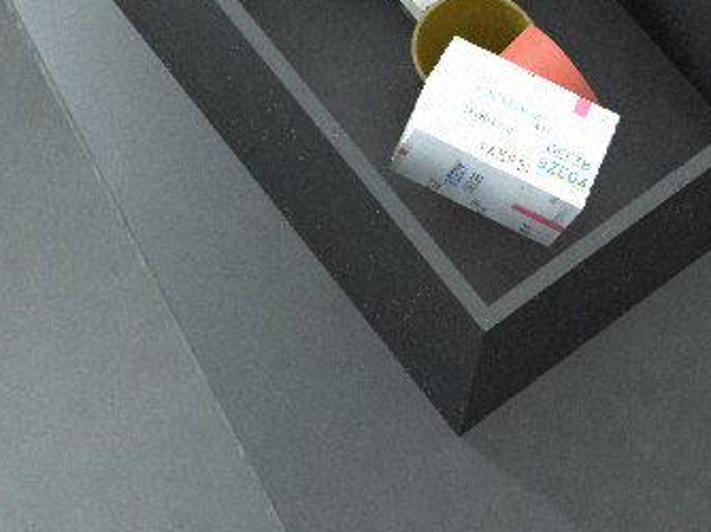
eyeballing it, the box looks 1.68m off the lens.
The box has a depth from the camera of 1.46m.
